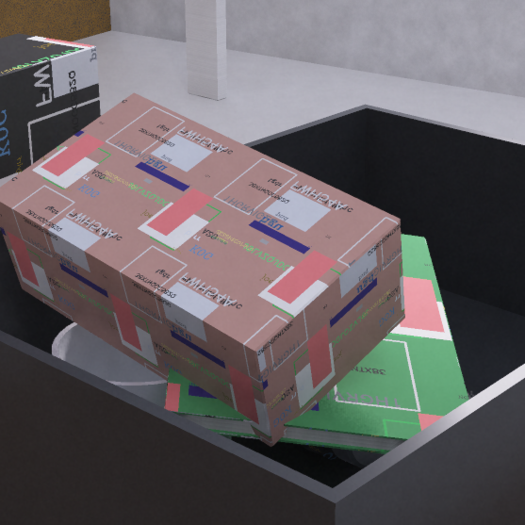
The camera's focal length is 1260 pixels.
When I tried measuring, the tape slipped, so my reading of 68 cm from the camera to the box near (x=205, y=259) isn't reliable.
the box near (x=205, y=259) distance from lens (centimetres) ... 55.1
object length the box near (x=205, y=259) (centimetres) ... 18.4
